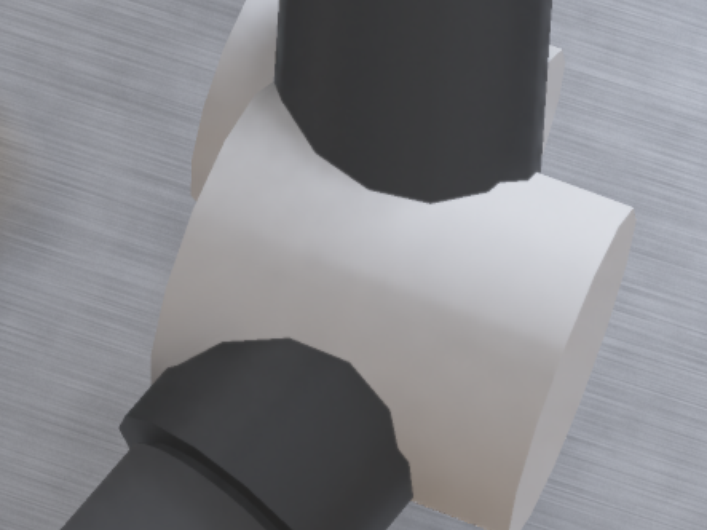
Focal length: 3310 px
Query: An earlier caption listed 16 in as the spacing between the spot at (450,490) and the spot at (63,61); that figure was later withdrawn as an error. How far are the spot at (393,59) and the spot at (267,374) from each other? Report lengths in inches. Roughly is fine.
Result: Roughly 3 in.
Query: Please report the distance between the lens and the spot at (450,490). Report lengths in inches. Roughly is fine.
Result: Roughly 33 in.
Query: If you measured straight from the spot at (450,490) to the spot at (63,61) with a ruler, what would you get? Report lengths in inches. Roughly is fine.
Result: Roughly 19 in.
